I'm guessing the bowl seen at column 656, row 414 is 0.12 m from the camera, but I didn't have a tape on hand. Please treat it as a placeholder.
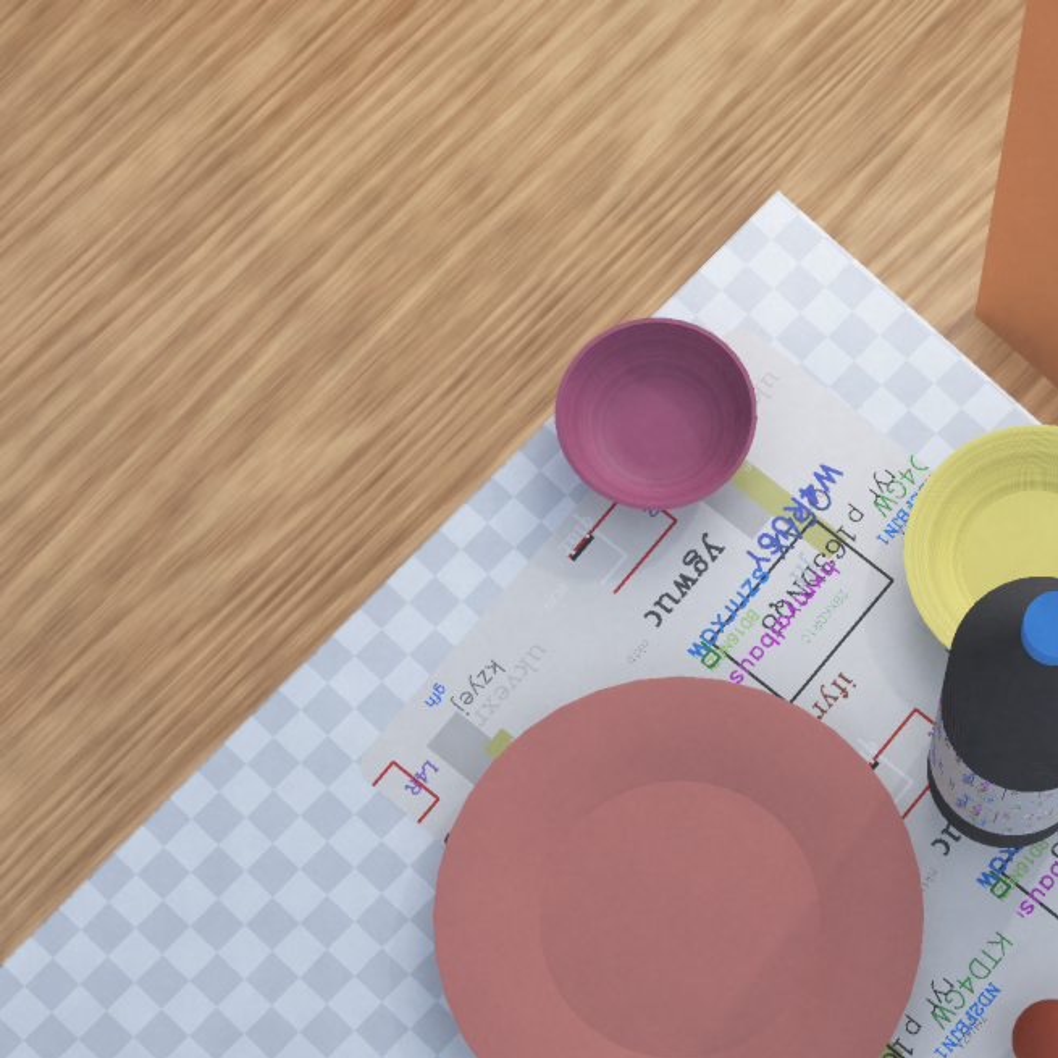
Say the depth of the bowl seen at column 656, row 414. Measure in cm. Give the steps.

Actual size ≈ 11.1 cm
Edge pixels: (556, 413), (756, 413)
Apparent size = 756 - 556 = 200 px
Focal length ≈ 2770 px
Depth = focal length × actual size / apparent size = 2770 × 11.1 / 200 = 153.7 cm
